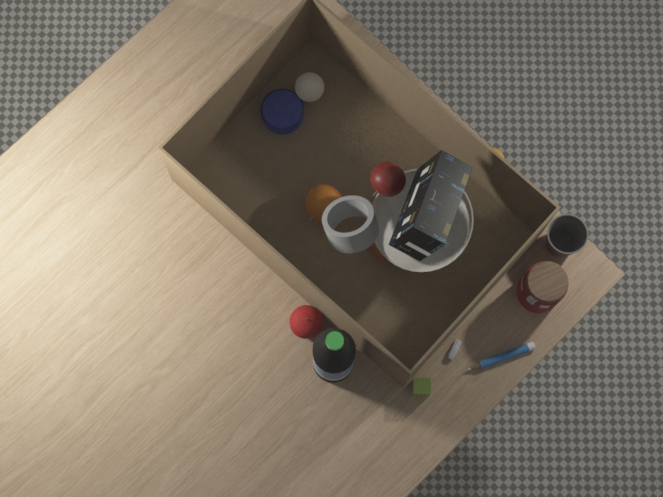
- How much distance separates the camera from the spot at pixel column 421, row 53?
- 3.31 meters
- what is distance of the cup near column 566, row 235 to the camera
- 2.52 meters
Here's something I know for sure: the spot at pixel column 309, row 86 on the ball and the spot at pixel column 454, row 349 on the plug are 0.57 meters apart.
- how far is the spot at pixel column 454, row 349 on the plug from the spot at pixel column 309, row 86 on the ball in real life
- 0.57 meters
